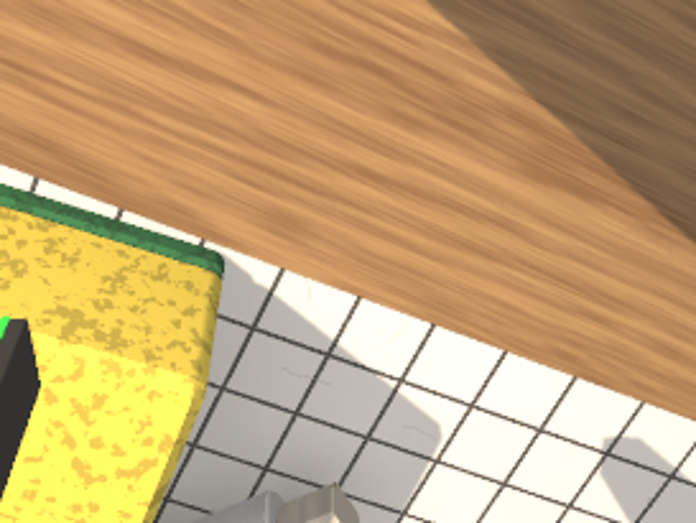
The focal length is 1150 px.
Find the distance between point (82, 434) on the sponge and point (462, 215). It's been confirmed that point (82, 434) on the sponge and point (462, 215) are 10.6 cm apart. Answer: It comes to 10.6 cm.
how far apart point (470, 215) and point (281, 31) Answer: 6.8 cm
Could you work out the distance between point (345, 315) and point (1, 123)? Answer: 10 cm
